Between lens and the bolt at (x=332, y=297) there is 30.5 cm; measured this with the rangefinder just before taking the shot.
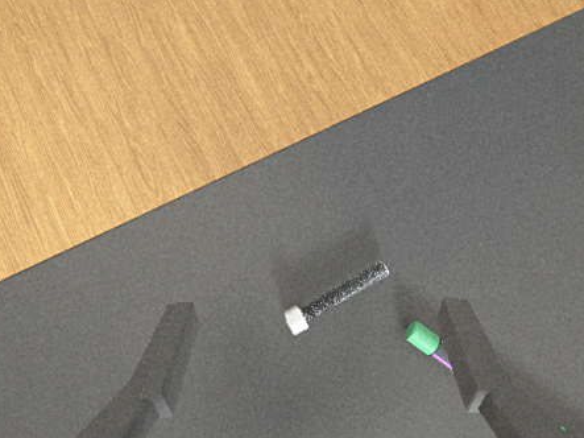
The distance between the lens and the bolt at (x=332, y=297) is 30.5 cm.
